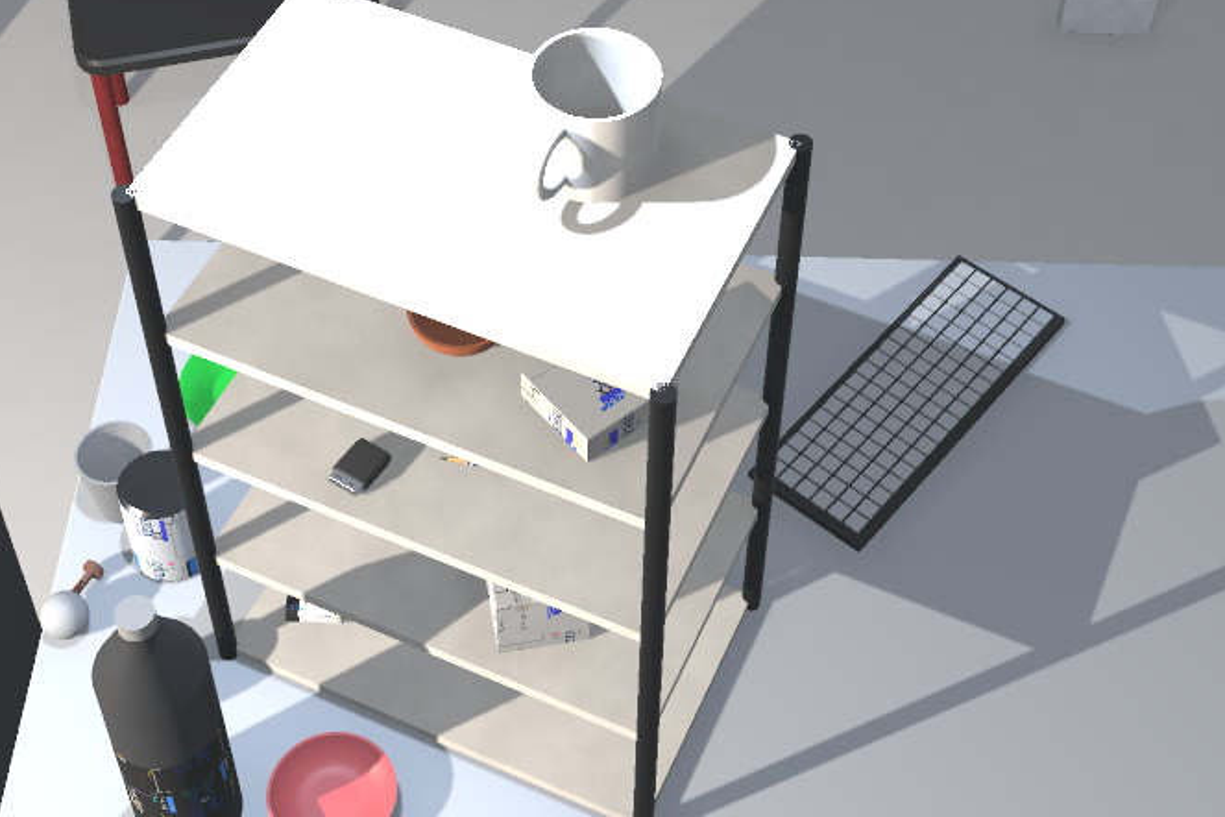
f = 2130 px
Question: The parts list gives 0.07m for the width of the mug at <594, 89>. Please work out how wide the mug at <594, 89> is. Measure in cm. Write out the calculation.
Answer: True span ≈ 7.0 cm (your figure)
No estimate is needed, so the answer is 7.0 cm.
